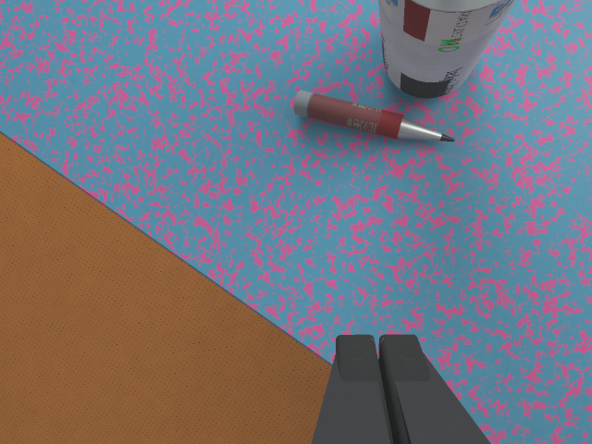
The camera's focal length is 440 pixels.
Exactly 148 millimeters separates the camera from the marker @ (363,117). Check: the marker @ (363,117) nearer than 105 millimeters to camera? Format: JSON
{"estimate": false}
